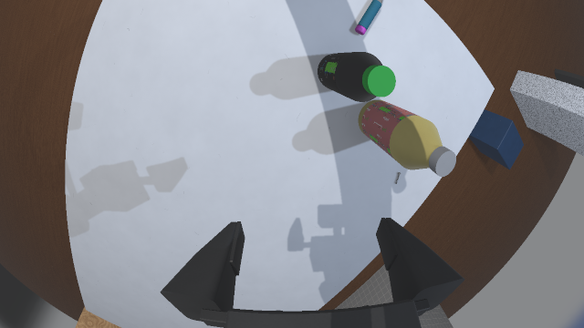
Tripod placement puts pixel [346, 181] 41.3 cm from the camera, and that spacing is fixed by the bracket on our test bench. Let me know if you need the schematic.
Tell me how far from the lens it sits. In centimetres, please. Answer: Using the given value, 41.3 cm.
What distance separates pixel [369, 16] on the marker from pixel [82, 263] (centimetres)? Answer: It comes to 89.2 cm.
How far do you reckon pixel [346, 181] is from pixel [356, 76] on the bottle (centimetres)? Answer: I get 23.4 cm.
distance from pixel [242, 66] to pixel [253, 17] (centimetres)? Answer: Straight line: 7.3 cm.
